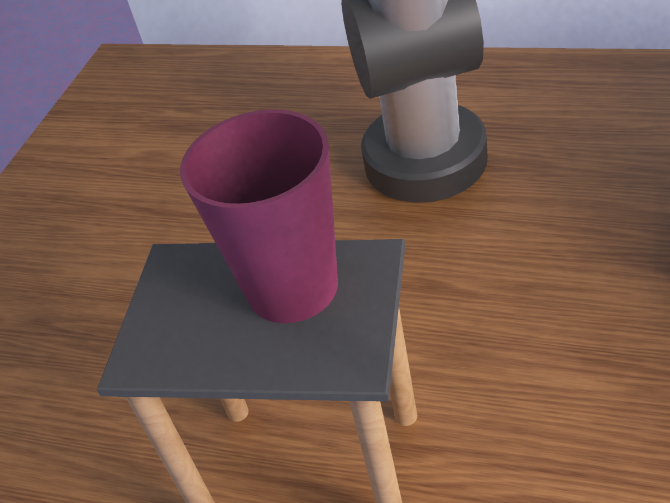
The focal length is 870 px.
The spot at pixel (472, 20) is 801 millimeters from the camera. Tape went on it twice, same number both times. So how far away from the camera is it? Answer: 801 millimeters from the camera.
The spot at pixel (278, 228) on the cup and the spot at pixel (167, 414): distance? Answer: 180 millimeters
